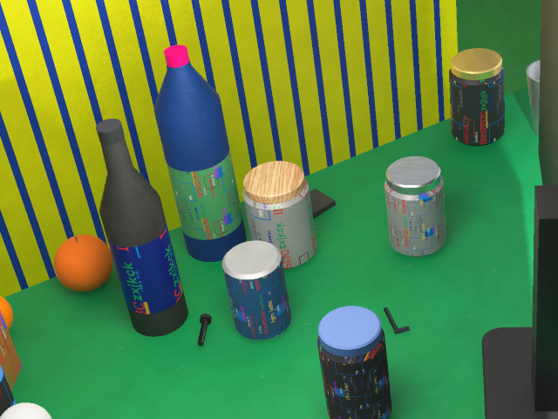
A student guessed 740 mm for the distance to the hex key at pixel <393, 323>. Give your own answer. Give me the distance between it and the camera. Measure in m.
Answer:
1.305 metres
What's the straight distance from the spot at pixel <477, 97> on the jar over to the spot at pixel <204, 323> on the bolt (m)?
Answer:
0.541 metres
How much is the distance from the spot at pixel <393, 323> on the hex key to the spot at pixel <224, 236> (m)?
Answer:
0.278 metres
